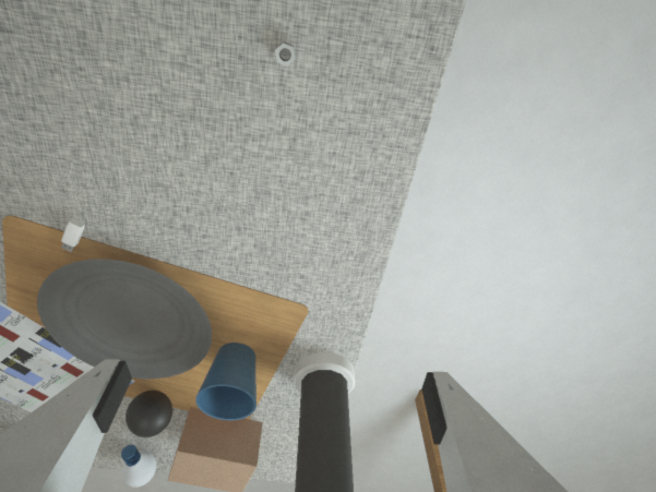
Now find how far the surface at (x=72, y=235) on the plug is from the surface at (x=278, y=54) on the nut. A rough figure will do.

~31 cm

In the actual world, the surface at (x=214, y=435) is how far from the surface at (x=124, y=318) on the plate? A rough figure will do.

~25 cm

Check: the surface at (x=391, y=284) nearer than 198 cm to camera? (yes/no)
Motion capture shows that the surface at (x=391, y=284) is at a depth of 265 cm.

No

